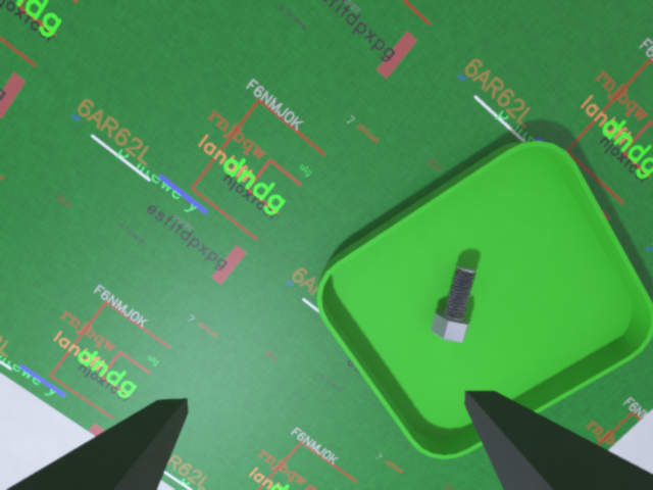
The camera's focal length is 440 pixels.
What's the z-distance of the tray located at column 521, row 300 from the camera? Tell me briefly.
About 43.9 centimeters.

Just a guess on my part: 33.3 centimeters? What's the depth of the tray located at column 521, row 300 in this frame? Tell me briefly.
Estimated at 43.9 centimeters.

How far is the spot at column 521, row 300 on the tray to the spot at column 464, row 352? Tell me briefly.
roughly 7.7 centimeters

